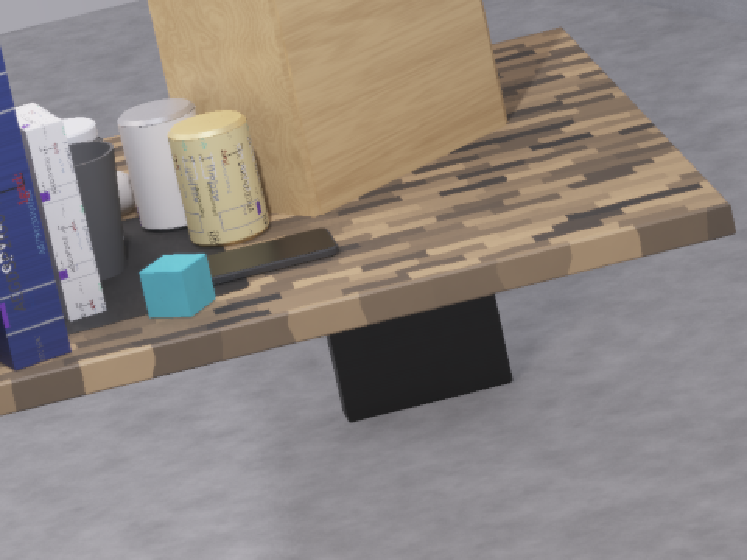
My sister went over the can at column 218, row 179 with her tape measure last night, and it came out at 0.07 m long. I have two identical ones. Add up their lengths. 0.14 m
